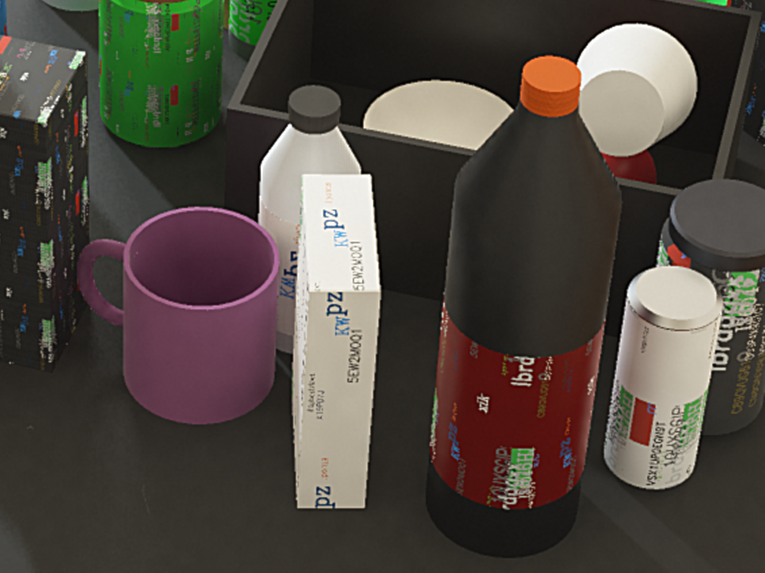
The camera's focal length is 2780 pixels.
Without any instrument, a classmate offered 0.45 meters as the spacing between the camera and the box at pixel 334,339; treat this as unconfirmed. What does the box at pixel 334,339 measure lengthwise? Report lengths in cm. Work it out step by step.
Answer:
Depth ≈ 158.0 cm
Endpoints: (327, 507), (344, 175)
Size in pixels = sqrt((344 - 327)^2 + (507 - 175)^2) = 332 px
Physical size = depth * size in pixels / focal length = 158.0 * 332 / 2780 = 18.9 cm
